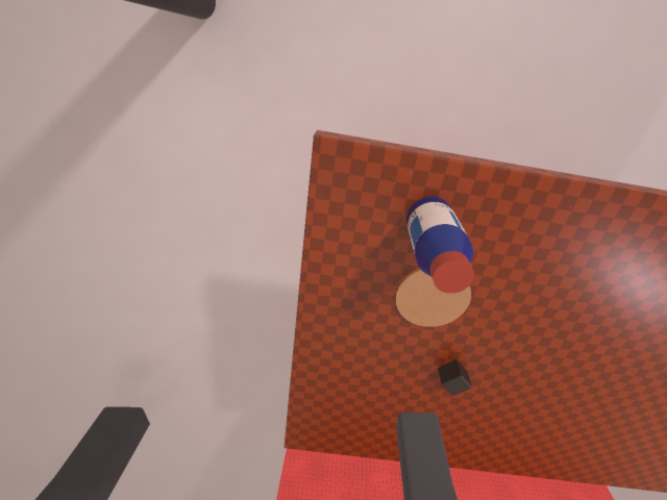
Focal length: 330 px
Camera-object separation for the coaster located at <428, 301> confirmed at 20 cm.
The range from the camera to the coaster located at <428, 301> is 20 cm.
